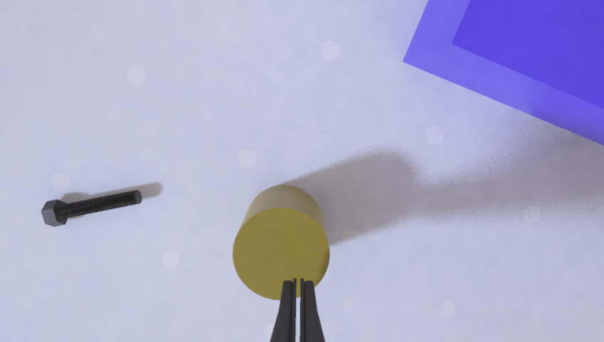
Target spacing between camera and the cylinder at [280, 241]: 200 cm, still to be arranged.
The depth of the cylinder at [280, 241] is 11.3 cm.
